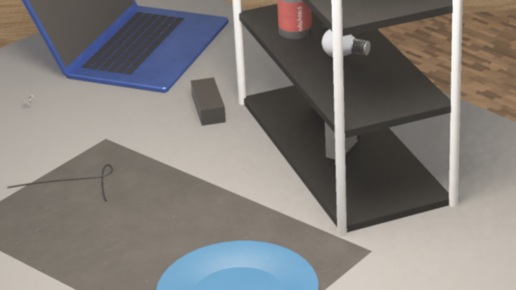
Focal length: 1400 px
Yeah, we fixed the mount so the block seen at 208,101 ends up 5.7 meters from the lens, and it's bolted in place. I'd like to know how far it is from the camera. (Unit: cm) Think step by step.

Distance from the camera = 570.0 cm (as stated)
So the depth is 570.0 cm.
